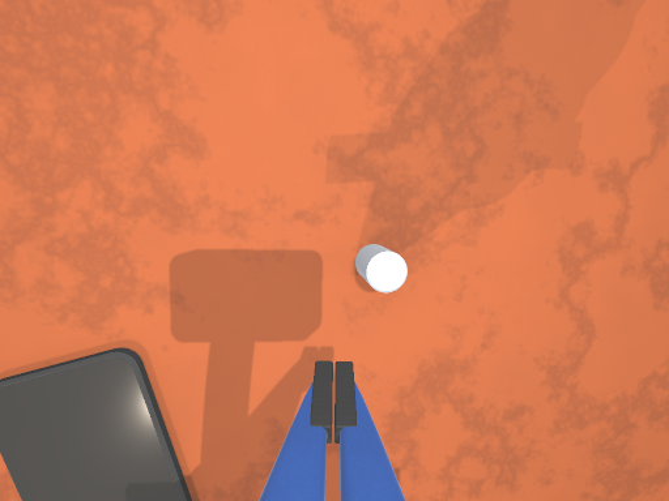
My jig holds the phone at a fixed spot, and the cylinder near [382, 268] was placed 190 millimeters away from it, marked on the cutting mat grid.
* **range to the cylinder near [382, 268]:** 190 millimeters
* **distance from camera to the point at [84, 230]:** 202 millimeters
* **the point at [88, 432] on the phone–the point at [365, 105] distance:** 259 millimeters
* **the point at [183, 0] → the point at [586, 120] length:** 259 millimeters
